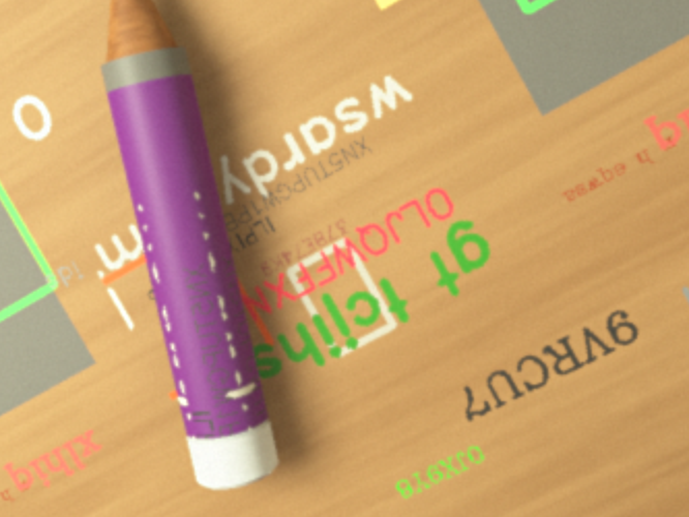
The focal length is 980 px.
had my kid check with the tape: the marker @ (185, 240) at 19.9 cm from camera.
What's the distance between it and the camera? 19.9 cm from the camera.
